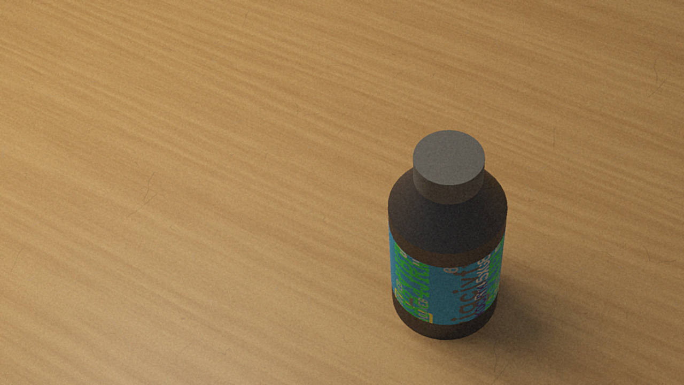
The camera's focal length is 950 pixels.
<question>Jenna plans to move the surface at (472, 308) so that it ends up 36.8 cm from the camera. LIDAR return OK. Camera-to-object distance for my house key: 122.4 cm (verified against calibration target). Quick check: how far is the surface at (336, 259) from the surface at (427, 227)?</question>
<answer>The distance is about 10.4 cm.</answer>
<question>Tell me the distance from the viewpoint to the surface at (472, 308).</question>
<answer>Approximately 44.6 cm.</answer>
